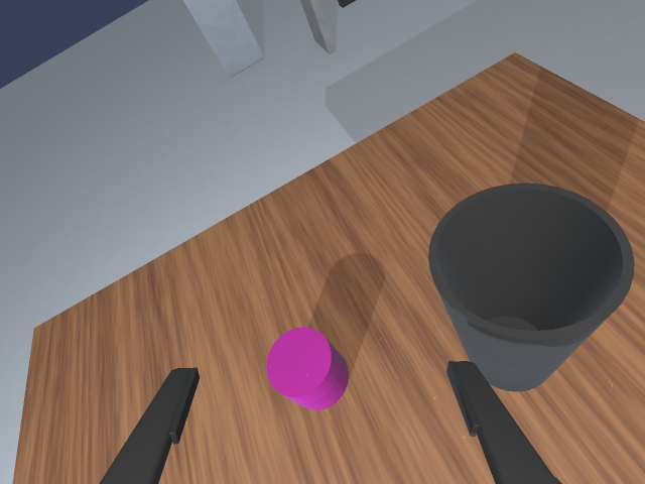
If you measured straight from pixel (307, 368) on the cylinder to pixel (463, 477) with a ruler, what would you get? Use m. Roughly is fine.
0.1 metres
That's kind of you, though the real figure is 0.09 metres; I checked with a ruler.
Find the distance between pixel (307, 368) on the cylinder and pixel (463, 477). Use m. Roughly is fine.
0.09 metres
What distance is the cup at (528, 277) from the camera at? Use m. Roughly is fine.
0.18 metres
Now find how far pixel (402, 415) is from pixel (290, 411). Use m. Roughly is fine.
0.07 metres
